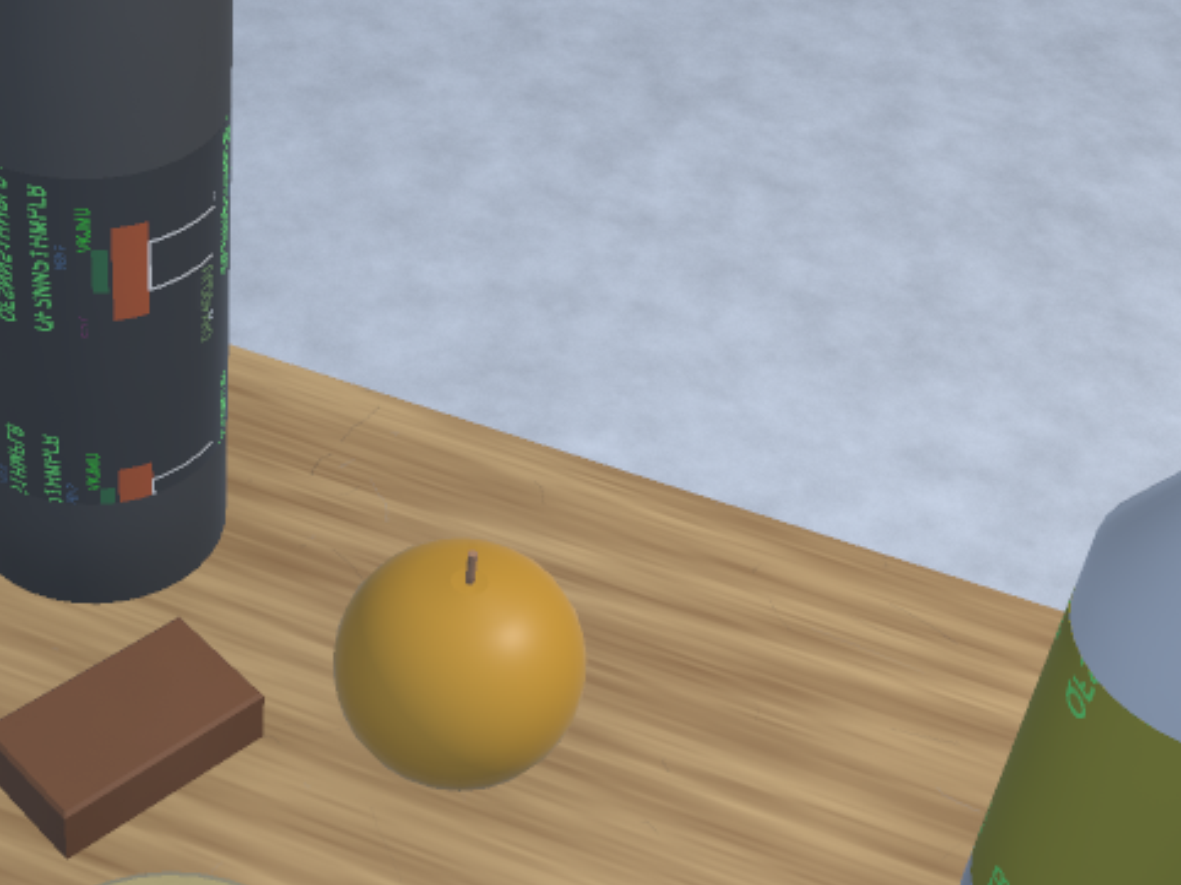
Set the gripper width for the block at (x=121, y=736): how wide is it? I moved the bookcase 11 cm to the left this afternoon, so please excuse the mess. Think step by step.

Depth ≈ 55.7 cm
Edge pixels: (86, 672), (163, 795)
Apparent span = √((163 - 86)² + (795 - 672)²) = 145 px
Focal length ≈ 2100 px
True span = depth · apparent span / focal length = 55.7 · 145 / 2100 = 3.8 cm
